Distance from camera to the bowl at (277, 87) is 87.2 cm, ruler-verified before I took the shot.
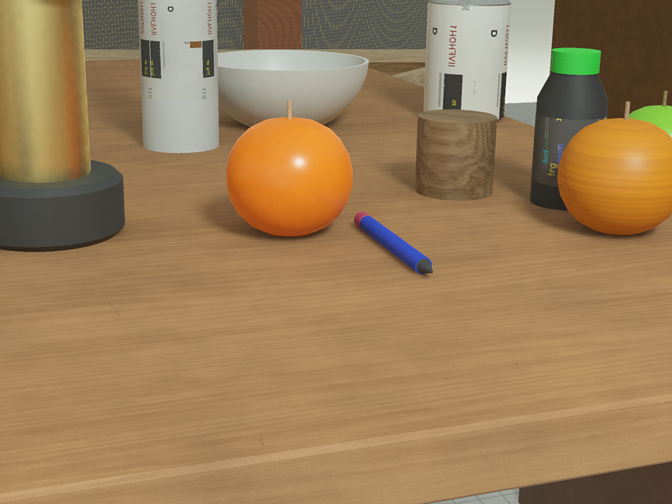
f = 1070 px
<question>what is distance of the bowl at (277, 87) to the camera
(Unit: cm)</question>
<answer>87.2 cm</answer>
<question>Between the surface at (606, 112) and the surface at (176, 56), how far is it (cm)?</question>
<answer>approximately 32.5 cm</answer>
